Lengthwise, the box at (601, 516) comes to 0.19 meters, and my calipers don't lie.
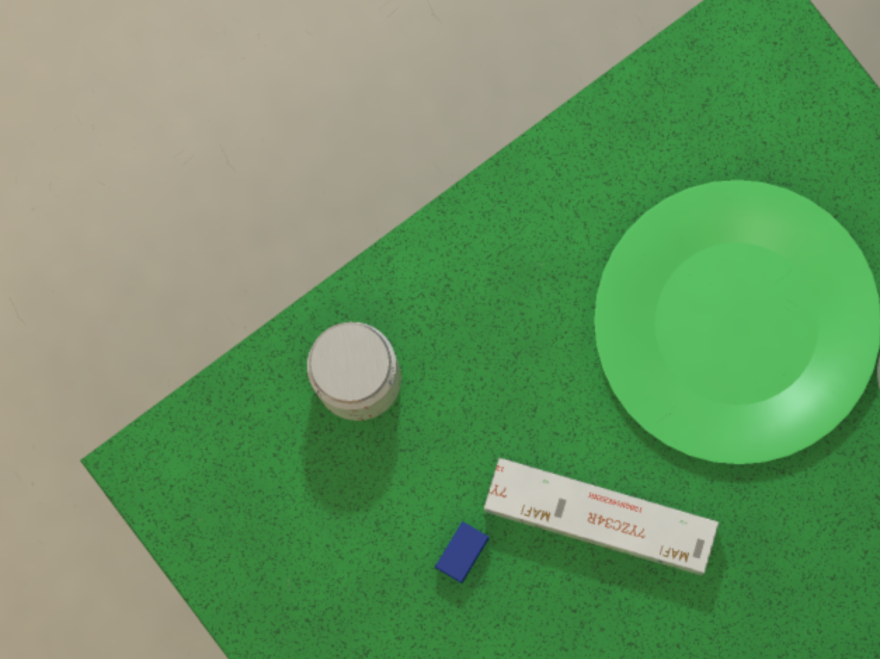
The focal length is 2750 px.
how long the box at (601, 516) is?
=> 0.19 meters
